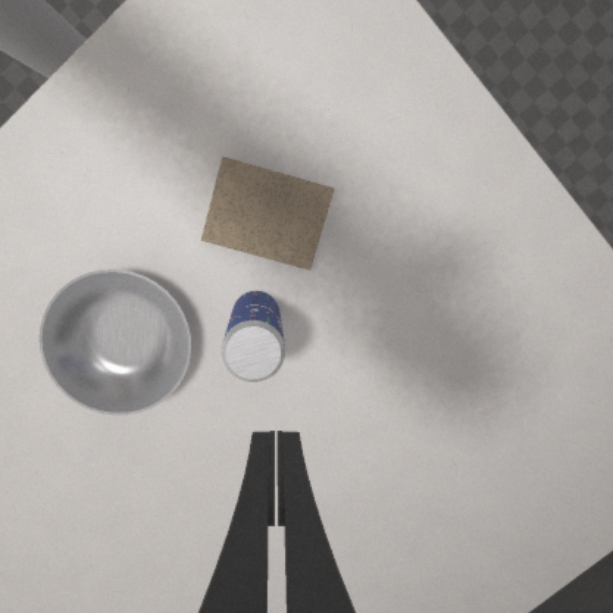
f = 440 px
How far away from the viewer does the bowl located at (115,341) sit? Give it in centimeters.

Estimated at 47.5 centimetres.

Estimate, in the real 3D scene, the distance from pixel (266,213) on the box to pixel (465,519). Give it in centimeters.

It comes to 44 centimetres.

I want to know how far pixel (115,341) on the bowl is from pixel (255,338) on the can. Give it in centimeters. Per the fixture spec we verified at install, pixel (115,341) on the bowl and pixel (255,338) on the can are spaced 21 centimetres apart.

Straight line: 21 centimetres.

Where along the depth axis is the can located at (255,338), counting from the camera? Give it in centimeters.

35.4 centimetres.

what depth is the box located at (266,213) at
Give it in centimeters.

Depth: 44.1 centimetres.

